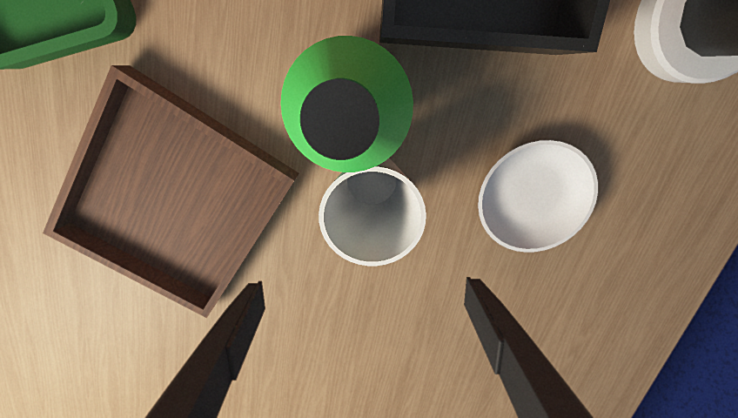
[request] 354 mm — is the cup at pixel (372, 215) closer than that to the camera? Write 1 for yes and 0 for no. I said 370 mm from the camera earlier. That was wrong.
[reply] 1
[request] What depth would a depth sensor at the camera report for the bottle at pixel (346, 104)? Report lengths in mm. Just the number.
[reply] 137
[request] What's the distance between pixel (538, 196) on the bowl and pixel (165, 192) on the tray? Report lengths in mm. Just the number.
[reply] 312
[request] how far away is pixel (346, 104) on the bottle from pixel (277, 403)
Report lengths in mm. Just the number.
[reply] 371
